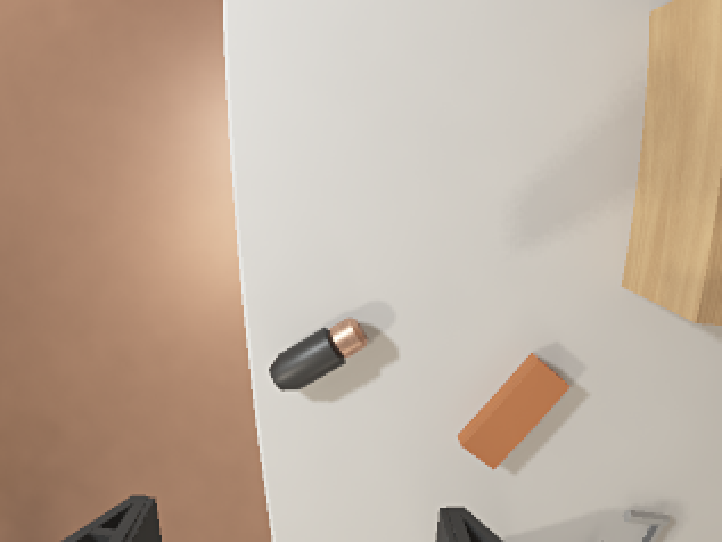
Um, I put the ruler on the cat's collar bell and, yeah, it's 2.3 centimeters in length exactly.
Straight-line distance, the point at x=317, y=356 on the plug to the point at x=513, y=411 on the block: 9.6 centimeters.
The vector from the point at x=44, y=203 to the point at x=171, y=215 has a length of 32 centimeters.
